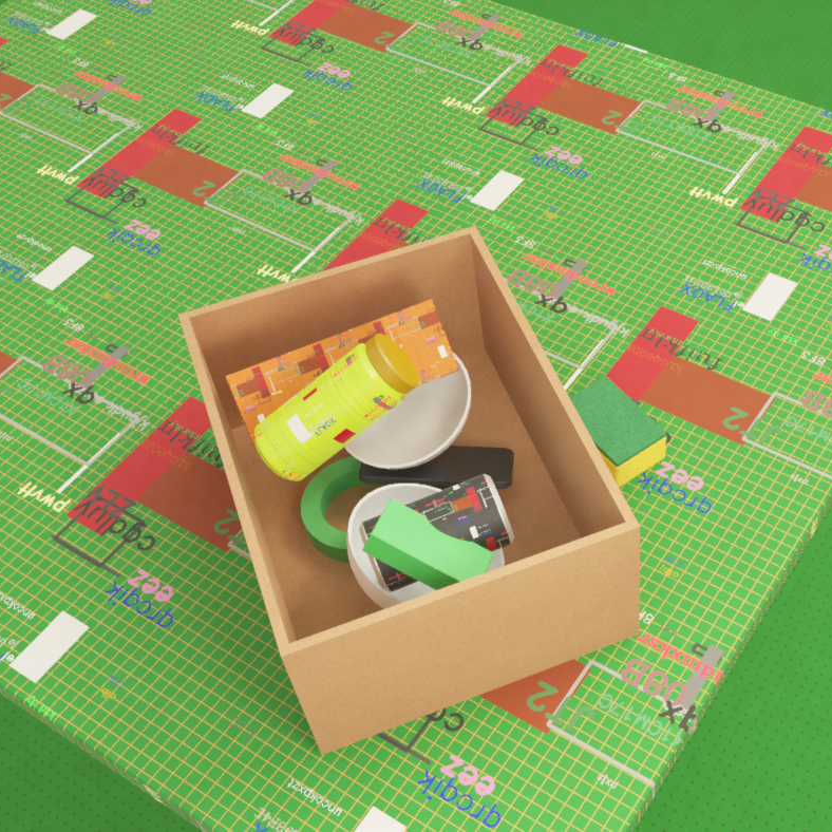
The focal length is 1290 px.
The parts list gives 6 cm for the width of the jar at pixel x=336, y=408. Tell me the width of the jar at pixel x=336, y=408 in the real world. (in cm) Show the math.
Real size = 6.0 cm (from the question)
Answer: 6.0 cm
